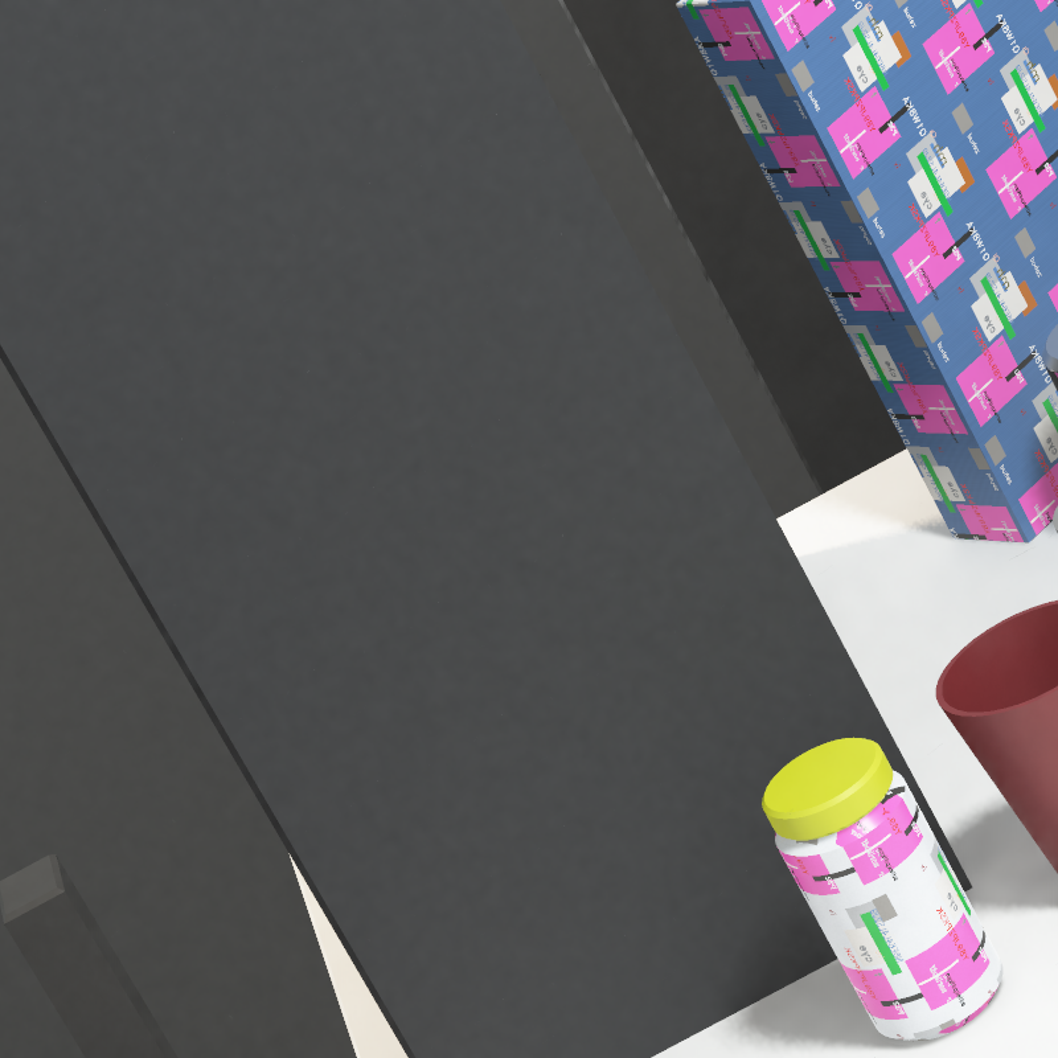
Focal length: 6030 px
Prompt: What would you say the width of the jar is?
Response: roughly 0.06m

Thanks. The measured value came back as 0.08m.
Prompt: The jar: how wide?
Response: 0.08m

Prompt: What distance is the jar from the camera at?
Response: roughly 3.36m

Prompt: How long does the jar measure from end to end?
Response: roughly 0.18m

